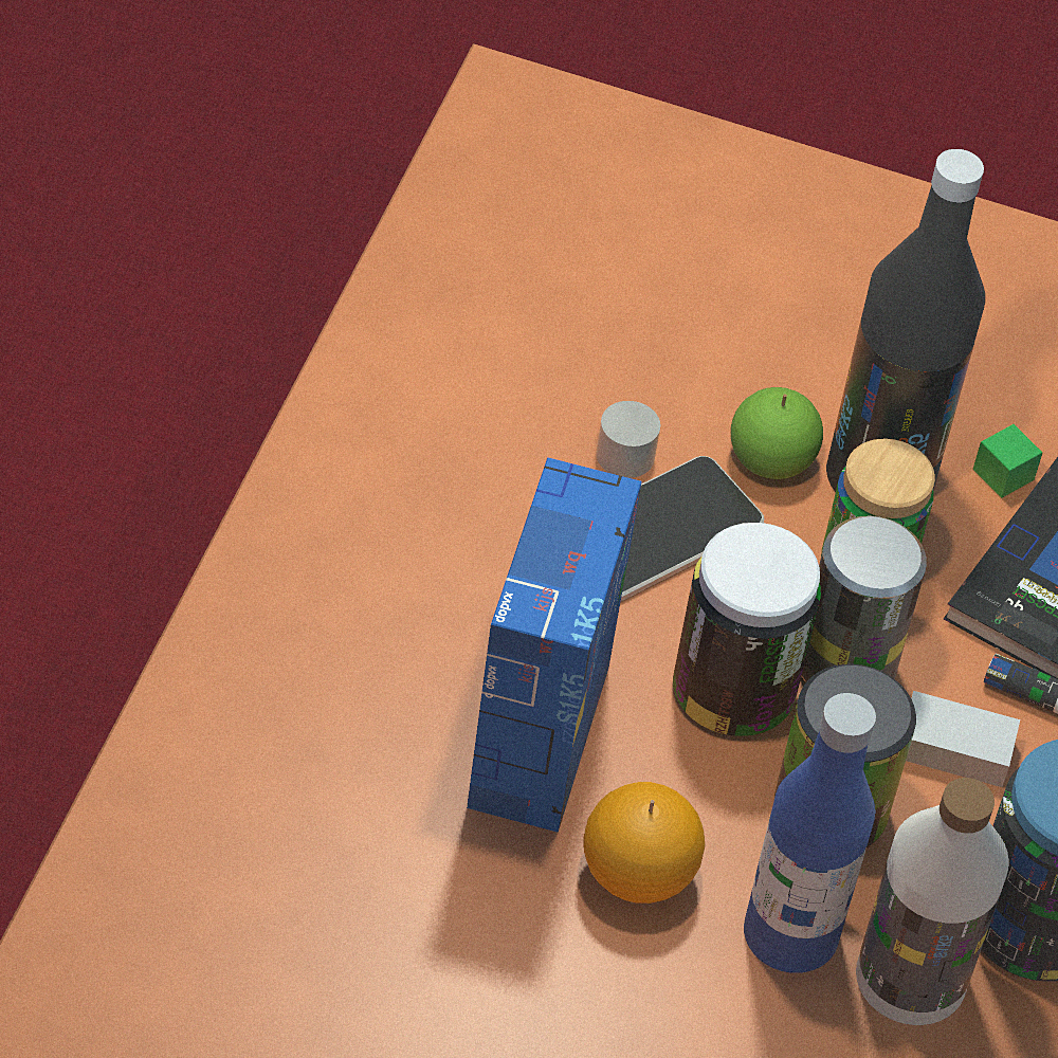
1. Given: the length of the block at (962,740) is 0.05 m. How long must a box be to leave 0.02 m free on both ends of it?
0.09 m.
